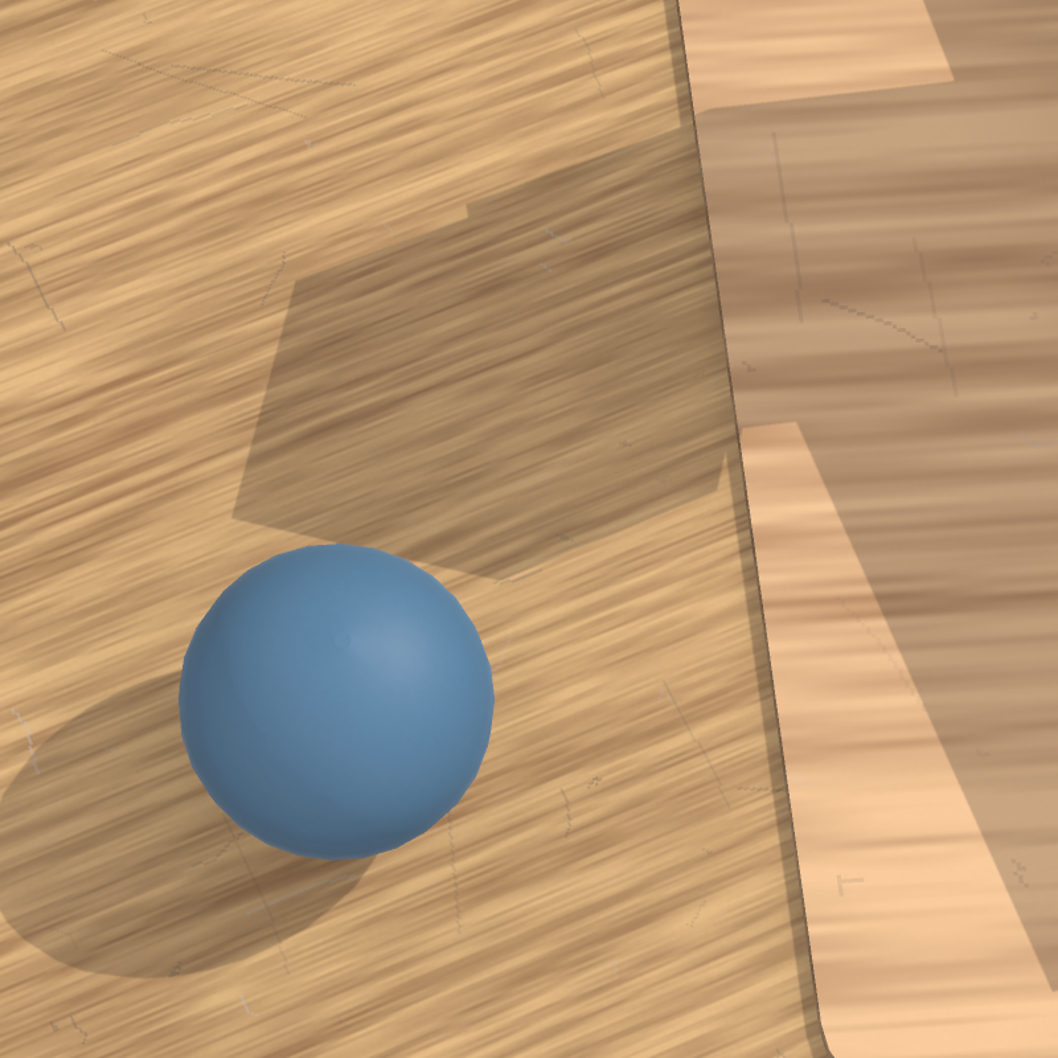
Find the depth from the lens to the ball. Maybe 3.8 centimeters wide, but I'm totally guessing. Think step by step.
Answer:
True span: about 4.2 cm
Edges: (224, 589), (448, 813)
Span in the image = sqrt((448 - 224)^2 + (813 - 589)^2) = 317 px
Focal length: about 4600 px
Depth = focal length * true span / span in the image = 4600 * 4.2 / 317 = 60.9 cm
